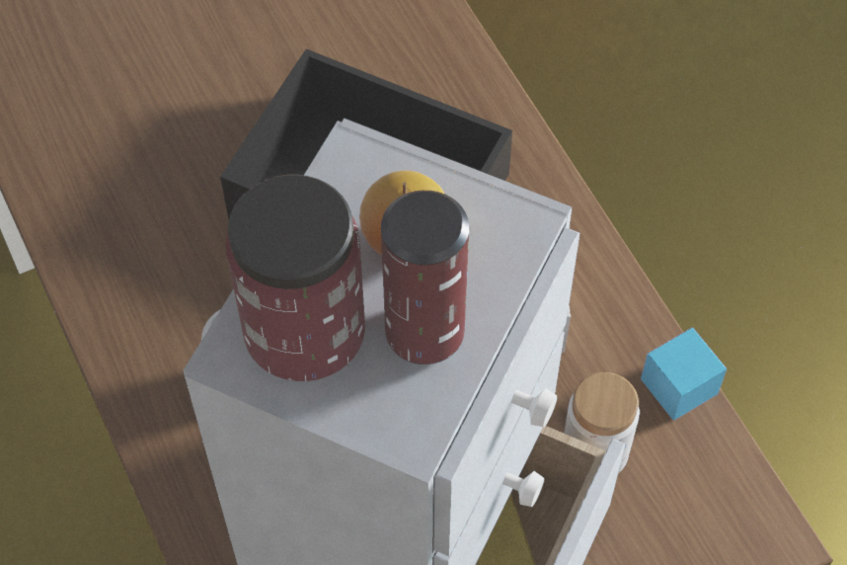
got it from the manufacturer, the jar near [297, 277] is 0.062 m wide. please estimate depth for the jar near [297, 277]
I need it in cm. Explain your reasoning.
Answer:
True size = 6.2 cm (from the question)
Opposite edges: (232, 282), (361, 273)
Size in the image = √((361 - 232)² + (282 - 273)²) = 129 px
Focal length ≈ 1610 px
Distance from the camera = focal length × true size / size in the image = 1610 × 6.2 / 129 = 77.4 cm
